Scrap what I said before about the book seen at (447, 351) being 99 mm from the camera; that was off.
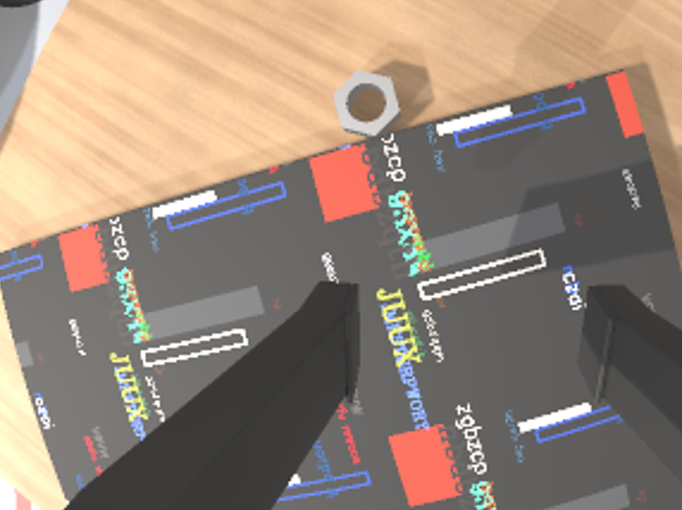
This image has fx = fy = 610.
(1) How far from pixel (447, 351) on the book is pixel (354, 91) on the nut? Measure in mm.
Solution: 88 mm
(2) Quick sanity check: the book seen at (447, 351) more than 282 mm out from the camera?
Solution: No
